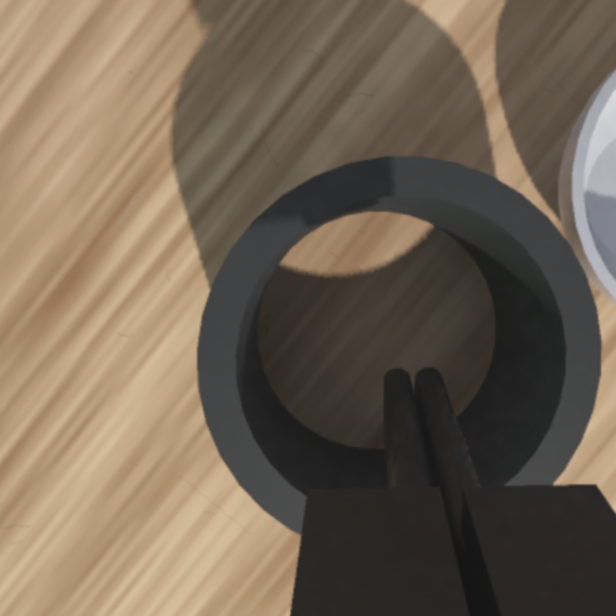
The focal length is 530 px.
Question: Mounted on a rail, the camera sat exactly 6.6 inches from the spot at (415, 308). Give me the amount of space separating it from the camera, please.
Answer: The camera sees the spot at (415, 308) at a depth of 6.6 inches.

